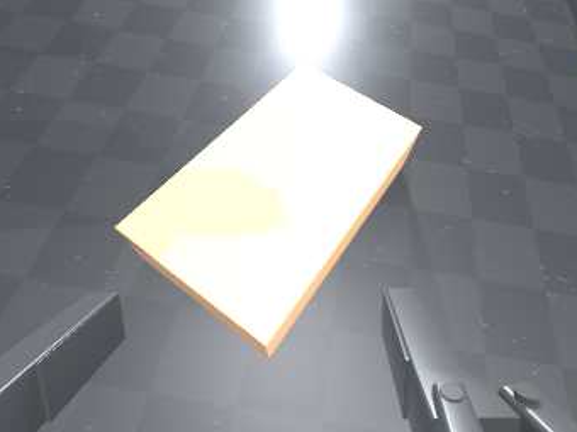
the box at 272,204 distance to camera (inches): 10
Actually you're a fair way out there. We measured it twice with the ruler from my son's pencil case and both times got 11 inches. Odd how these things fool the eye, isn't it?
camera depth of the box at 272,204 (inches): 11
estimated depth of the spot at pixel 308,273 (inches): 10
